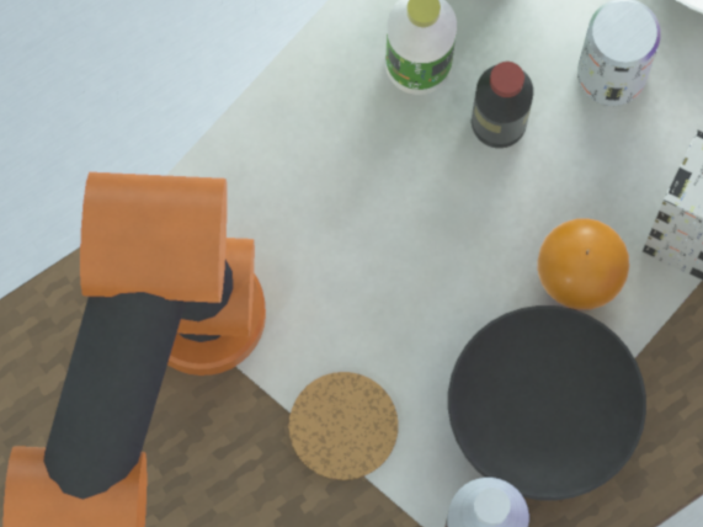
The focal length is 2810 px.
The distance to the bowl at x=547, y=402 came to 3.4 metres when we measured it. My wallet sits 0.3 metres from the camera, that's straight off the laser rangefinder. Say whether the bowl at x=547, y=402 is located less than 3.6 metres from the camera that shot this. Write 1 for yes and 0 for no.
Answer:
1
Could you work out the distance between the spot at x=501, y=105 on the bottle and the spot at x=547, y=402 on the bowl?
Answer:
0.4 metres
